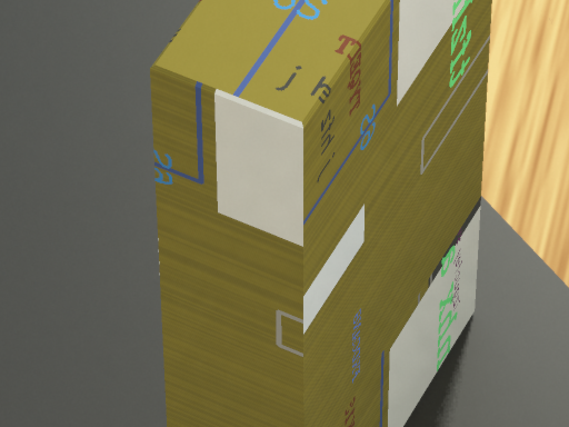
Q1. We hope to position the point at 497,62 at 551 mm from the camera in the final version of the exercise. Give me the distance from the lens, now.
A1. 1415 mm

